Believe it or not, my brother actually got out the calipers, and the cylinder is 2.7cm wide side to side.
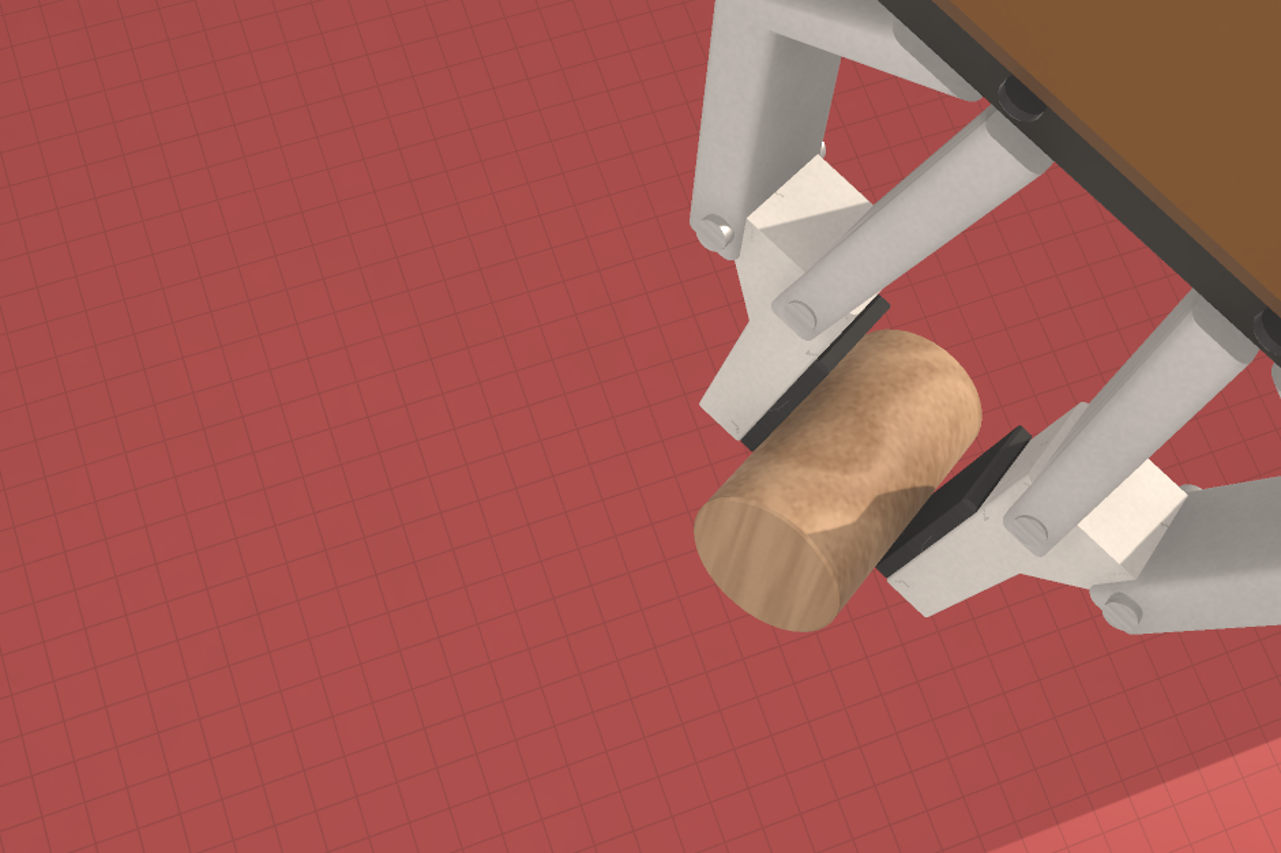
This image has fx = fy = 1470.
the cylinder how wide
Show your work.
Actual size = 2.7 cm (your figure)
So the width is 2.7 cm.
